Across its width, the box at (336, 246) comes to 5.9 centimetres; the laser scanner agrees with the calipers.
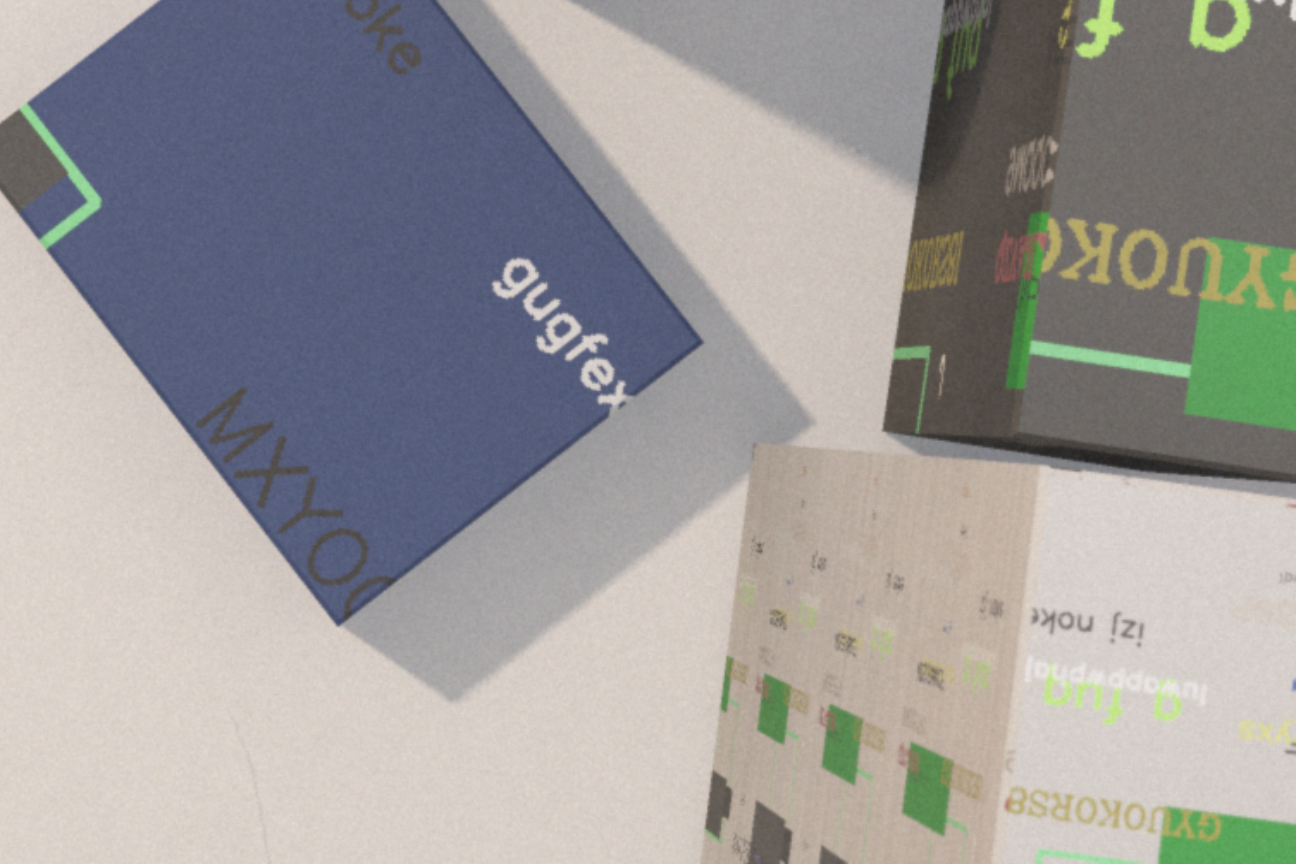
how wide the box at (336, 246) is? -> 5.9 centimetres
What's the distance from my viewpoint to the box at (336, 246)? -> 42.2 centimetres
